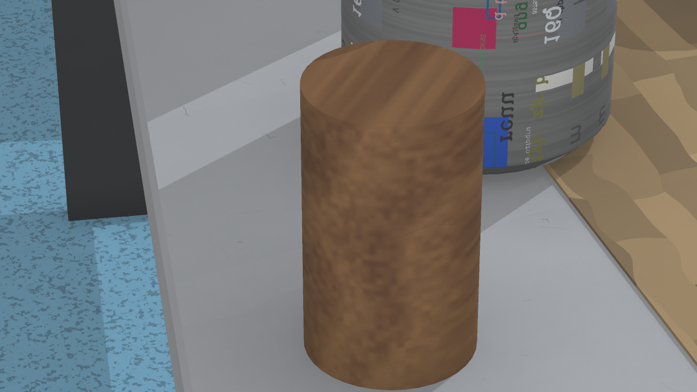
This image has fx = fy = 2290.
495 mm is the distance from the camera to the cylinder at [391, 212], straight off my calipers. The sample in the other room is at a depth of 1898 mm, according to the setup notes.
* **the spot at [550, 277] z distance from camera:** 559 mm
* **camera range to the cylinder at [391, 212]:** 495 mm
